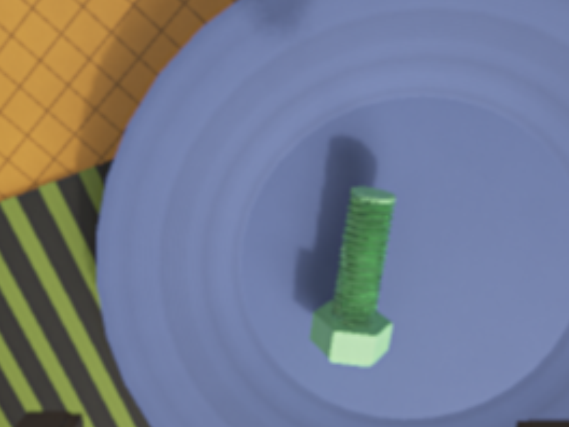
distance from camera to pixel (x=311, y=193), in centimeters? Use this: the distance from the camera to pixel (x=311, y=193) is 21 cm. 21 cm.
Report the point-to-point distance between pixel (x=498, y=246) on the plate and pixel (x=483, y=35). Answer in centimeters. Around 7.7 cm.
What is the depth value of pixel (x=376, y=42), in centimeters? Around 18.7 cm.
